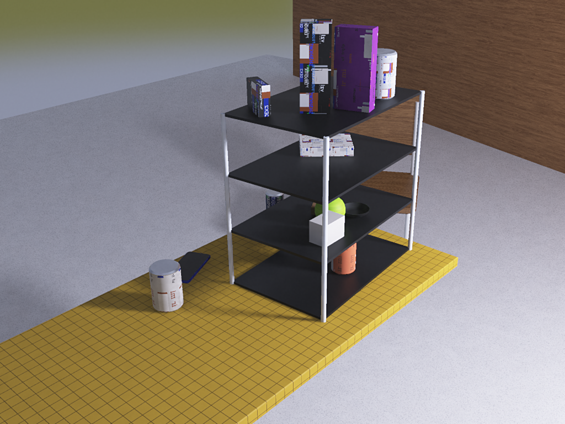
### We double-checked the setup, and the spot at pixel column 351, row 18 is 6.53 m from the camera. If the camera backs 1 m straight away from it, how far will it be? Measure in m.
7.53 m

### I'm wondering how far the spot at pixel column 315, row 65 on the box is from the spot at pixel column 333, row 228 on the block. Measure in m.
0.42 m

